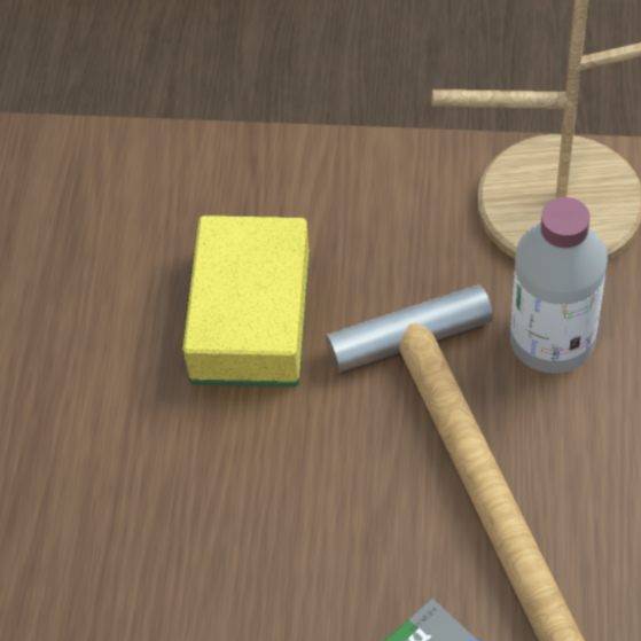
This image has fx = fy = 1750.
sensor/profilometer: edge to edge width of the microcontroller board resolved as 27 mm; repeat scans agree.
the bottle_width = 57 mm
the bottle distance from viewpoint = 1097 mm
